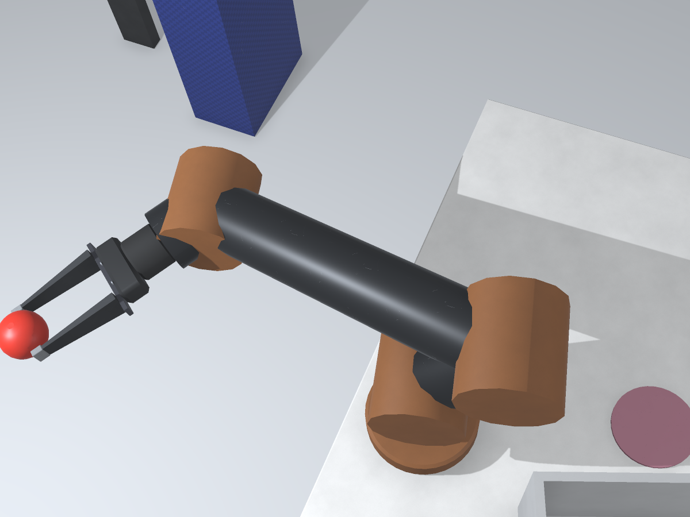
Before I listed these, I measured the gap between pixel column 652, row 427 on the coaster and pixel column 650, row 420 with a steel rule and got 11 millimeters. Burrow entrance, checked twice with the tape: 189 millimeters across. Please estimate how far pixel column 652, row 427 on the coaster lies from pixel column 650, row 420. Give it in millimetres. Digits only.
11
